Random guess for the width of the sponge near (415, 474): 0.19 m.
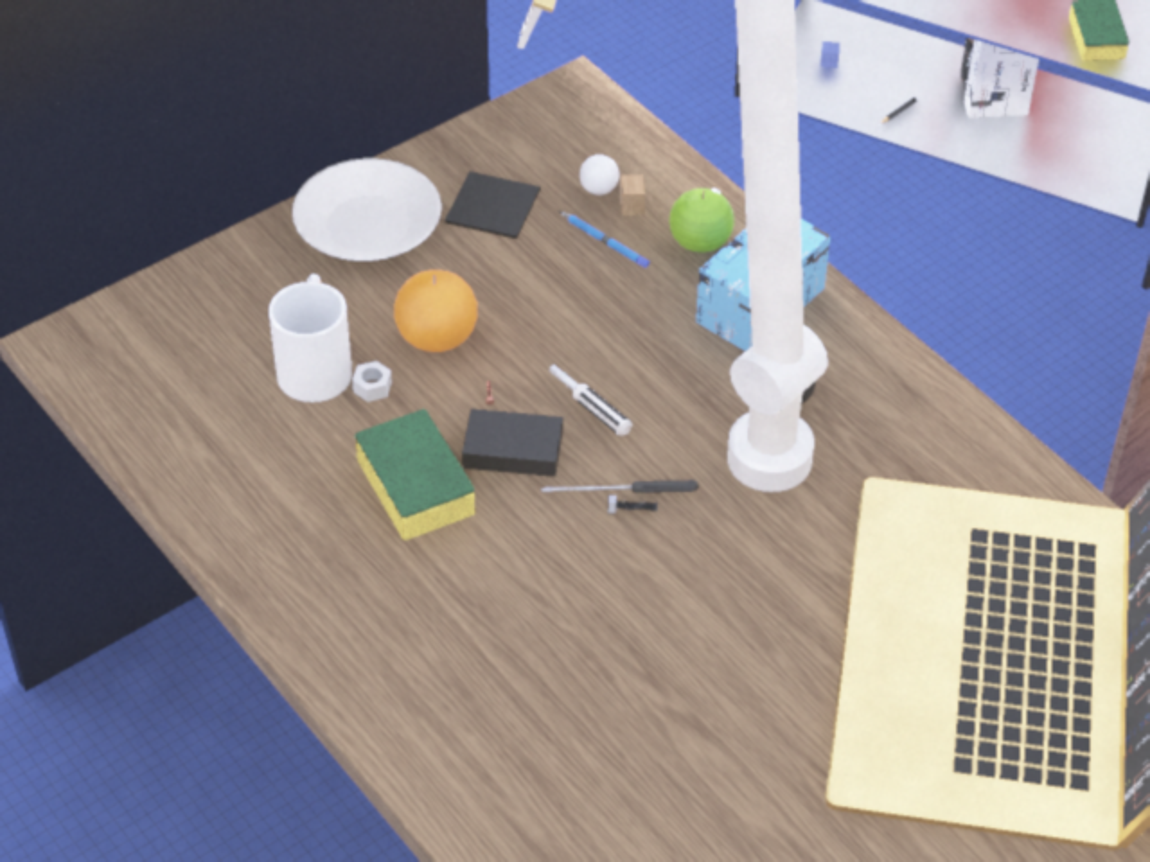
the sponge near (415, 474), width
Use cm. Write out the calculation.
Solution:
Depth: about 215.3 cm
Edge pixels: (377, 495), (452, 452)
Apparent span = sqrt((452 - 377)^2 + (495 - 452)^2) = 86 px
Focal length: about 2400 px
True span = depth * apparent span / focal length = 215.3 * 86 / 2400 = 7.7 cm
